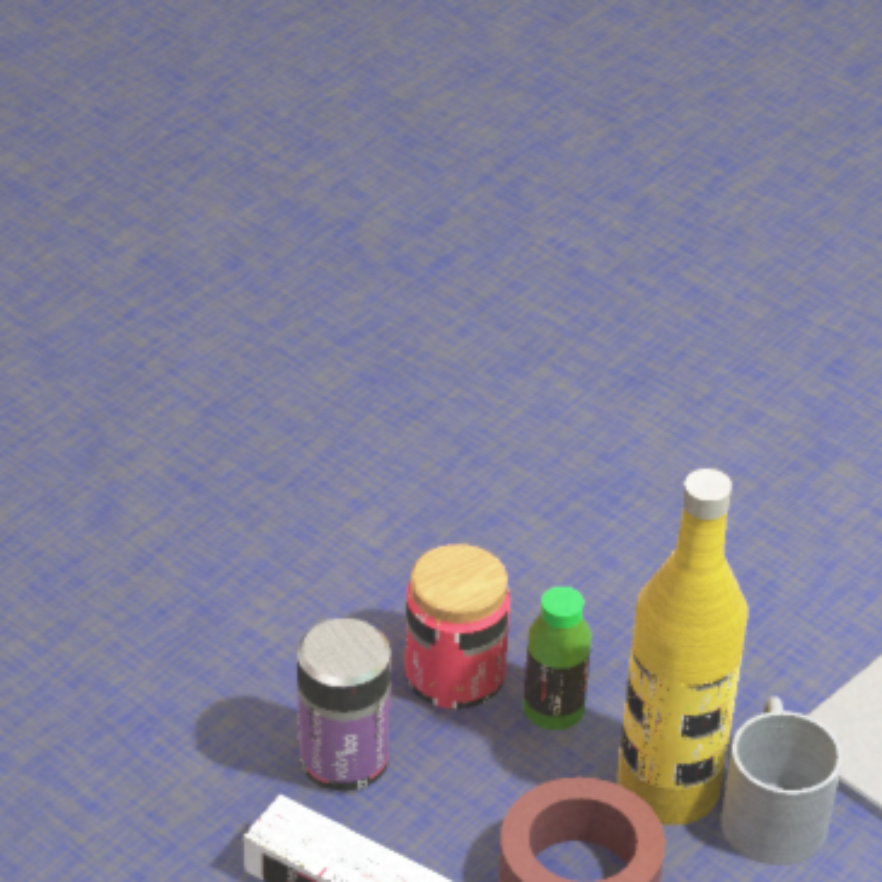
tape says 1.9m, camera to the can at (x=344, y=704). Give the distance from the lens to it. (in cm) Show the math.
Distance from the camera ~ 190.0 cm (from the question)
So the depth is 190.0 cm.
